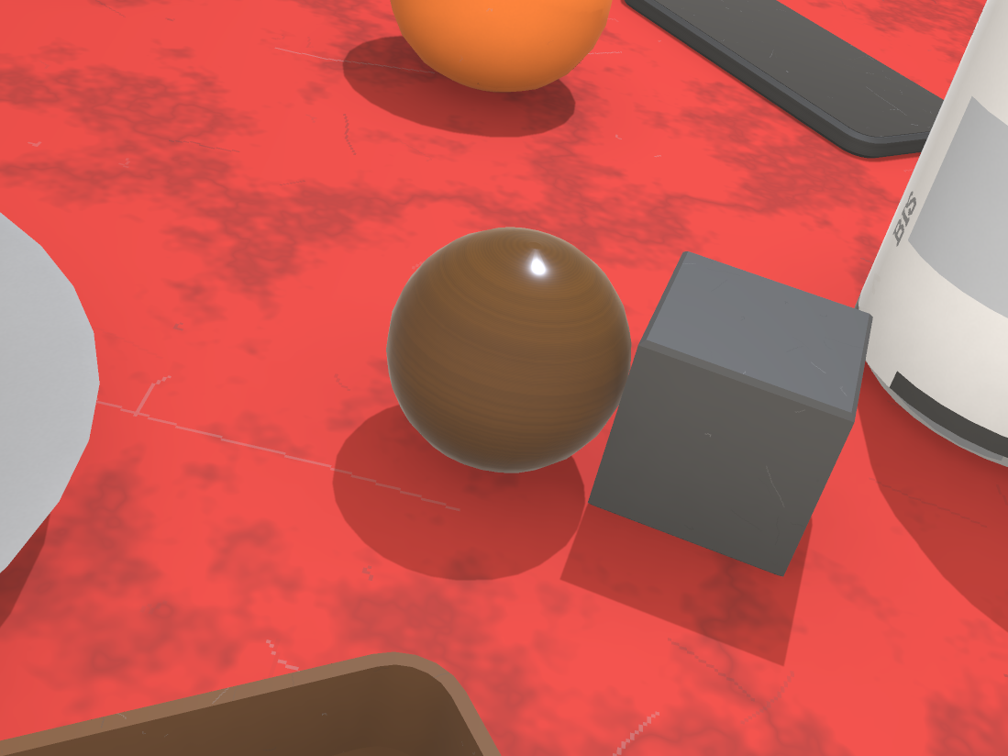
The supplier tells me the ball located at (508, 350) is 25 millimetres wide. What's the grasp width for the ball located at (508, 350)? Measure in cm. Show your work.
Real span = 2.5 cm (your figure)
No estimate is needed, so the answer is 2.5 cm.
